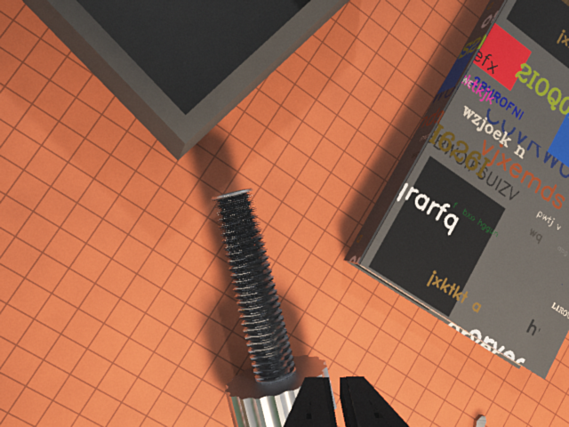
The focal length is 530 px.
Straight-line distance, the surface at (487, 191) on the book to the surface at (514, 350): 3.3 inches.
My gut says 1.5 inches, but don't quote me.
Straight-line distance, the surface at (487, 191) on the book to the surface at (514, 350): 3.3 inches.
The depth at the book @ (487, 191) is 10.8 inches.
